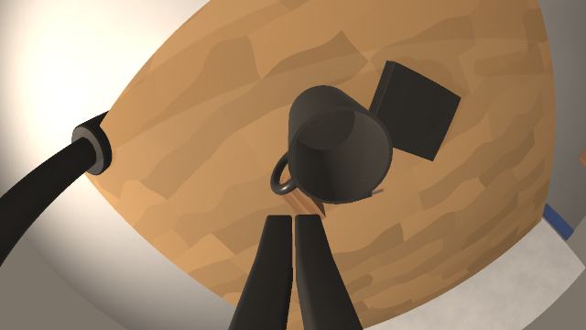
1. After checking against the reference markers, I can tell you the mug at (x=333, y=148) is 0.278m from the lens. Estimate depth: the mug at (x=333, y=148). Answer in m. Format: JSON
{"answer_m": 0.278}
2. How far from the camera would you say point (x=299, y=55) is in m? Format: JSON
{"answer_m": 0.231}
